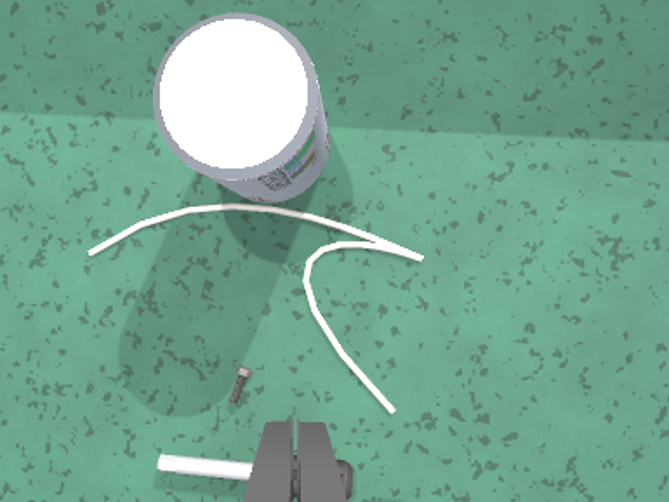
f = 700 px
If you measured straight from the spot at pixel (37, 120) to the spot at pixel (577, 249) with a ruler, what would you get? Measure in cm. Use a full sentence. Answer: Measured in 3D, the distance from the spot at pixel (37, 120) to the spot at pixel (577, 249) is 31.2 cm.
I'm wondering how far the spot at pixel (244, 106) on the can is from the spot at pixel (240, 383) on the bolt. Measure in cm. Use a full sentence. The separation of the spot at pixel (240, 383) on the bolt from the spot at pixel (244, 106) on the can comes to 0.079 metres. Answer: A string stretched from the spot at pixel (240, 383) on the bolt to the spot at pixel (244, 106) on the can would measure 7.9 cm.
